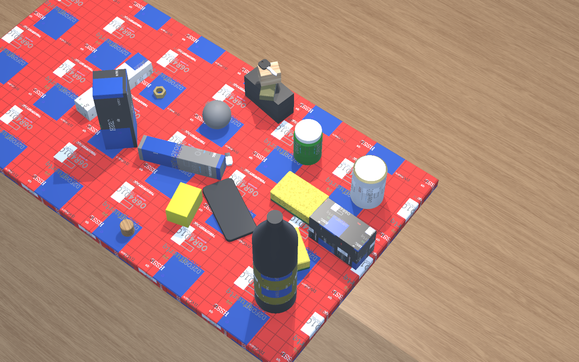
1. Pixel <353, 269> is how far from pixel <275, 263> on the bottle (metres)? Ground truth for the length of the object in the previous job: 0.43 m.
about 0.29 m
